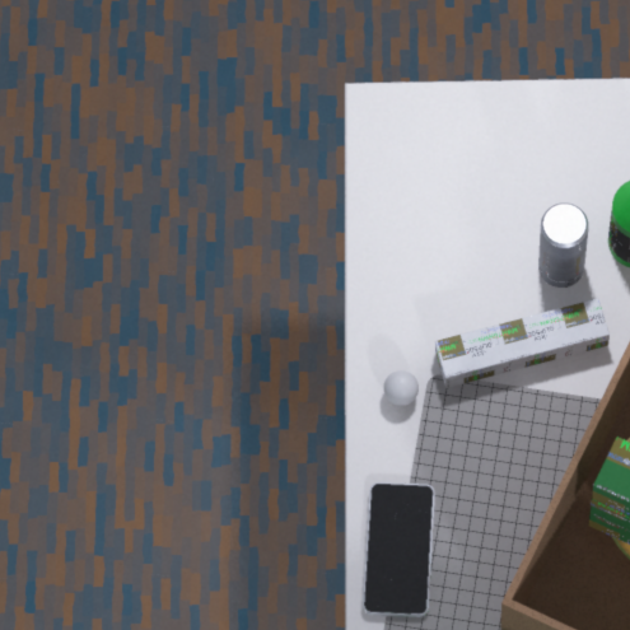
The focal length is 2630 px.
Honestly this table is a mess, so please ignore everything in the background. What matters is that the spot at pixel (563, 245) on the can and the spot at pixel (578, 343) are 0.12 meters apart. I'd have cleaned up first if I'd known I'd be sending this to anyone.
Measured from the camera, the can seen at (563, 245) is 2.77 meters away.
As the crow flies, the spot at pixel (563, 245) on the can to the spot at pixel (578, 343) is 0.12 meters.
